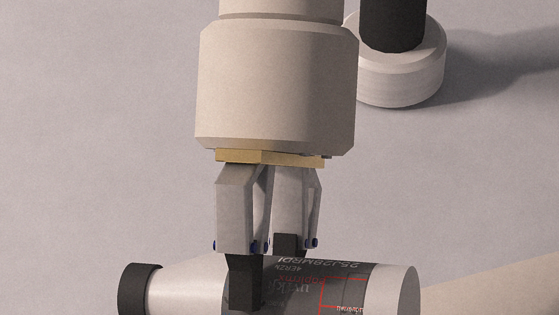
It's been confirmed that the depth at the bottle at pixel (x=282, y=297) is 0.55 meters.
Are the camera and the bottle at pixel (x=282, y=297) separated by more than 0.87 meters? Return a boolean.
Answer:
False
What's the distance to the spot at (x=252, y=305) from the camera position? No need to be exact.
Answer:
~0.54 meters
